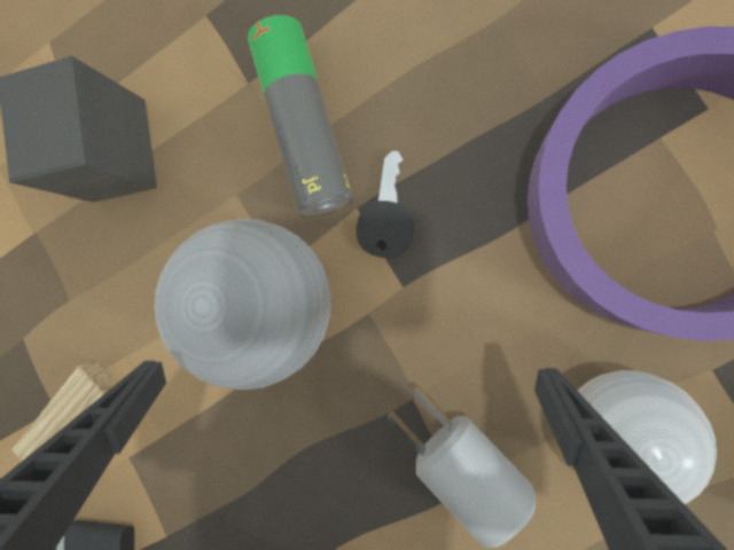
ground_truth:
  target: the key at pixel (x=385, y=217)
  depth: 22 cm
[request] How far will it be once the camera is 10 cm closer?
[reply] 12 cm
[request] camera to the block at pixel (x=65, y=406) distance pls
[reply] roughly 24 cm
